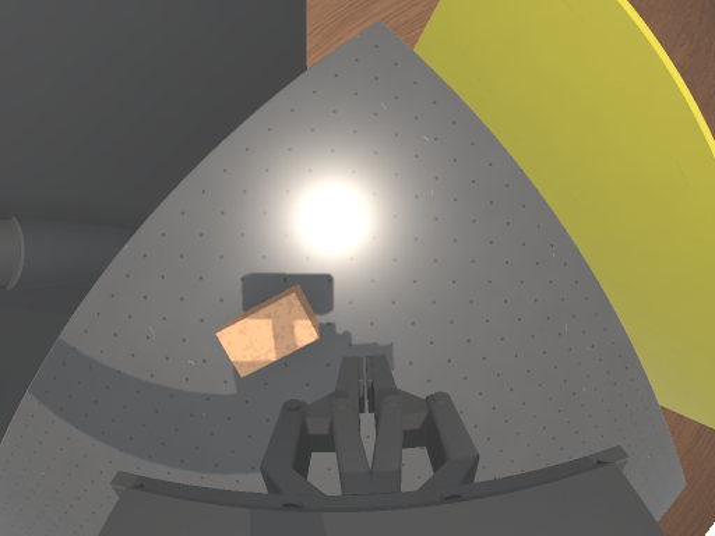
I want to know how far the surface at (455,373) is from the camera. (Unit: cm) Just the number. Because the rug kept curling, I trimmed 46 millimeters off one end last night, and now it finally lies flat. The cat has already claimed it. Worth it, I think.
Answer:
33
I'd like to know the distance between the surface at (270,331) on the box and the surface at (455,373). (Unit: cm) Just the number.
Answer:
19.1
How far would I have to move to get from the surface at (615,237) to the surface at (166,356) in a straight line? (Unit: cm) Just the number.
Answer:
64.3
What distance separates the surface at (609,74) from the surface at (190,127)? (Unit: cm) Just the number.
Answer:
55.2
